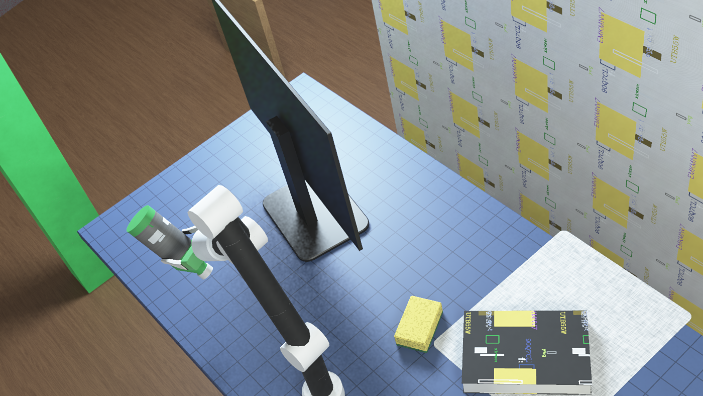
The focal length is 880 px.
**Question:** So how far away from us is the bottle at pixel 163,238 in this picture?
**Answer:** Roughly 1.62 metres

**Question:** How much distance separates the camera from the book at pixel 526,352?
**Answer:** Roughly 1.55 metres

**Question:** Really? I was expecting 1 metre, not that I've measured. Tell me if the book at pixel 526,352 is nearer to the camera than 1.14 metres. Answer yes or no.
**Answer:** No

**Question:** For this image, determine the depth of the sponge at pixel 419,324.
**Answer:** Roughly 1.63 metres

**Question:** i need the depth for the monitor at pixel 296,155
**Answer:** Roughly 1.72 metres

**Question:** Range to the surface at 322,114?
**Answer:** Roughly 2.11 metres

